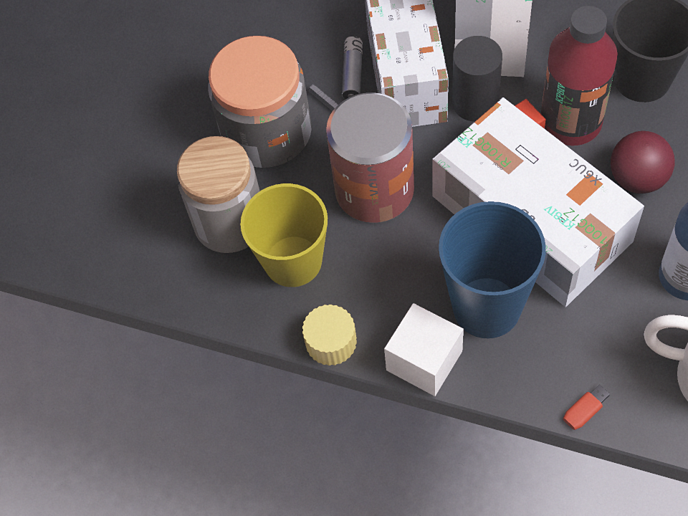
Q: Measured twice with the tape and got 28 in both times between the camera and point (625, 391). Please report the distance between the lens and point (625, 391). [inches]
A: 28
